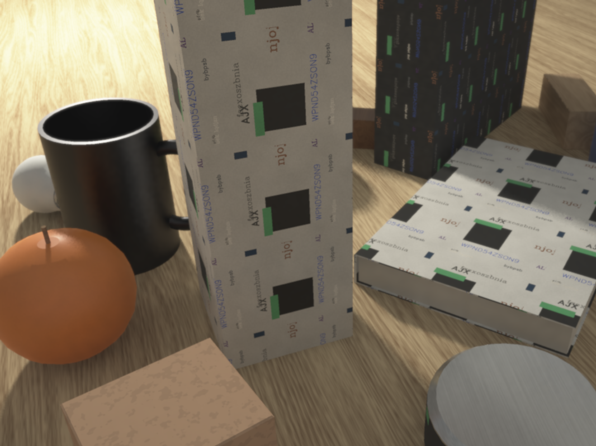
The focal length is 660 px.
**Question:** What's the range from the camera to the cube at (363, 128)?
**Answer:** The cube at (363, 128) is at a depth of 60.1 centimetres.

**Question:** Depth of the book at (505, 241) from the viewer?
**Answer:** The depth at the book at (505, 241) is 44.2 centimetres.

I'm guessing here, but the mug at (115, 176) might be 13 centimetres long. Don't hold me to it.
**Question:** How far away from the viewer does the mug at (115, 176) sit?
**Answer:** The z-distance from the camera to the mug at (115, 176) is 40.8 centimetres.

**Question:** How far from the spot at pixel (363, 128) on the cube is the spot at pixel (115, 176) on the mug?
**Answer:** The direct distance between the spot at pixel (115, 176) on the mug and the spot at pixel (363, 128) on the cube works out to 25.5 centimetres.

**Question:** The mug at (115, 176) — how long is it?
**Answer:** The span of the mug at (115, 176) along its longest direction is 12.3 centimetres.

